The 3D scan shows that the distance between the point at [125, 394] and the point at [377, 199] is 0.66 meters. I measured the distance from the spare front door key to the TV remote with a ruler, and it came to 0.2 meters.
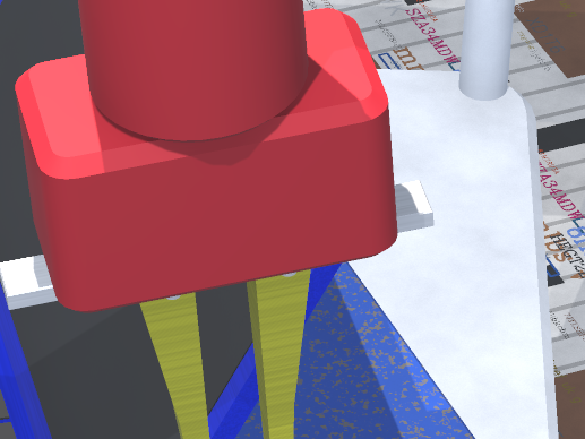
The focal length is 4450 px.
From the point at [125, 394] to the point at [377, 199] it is 0.66 meters.
